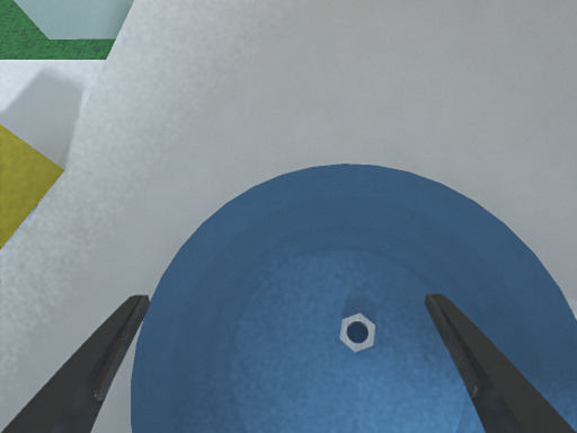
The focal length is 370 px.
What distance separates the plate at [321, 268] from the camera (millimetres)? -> That's 162 mm.
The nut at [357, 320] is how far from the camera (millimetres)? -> Estimated at 144 mm.
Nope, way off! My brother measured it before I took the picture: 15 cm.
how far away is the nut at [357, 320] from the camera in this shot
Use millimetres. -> From what you told me, 150 mm.
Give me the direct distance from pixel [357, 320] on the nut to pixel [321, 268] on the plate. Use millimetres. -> 29 mm
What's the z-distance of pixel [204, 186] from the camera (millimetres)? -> It's 203 mm away.
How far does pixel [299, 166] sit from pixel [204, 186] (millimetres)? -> It comes to 53 mm.
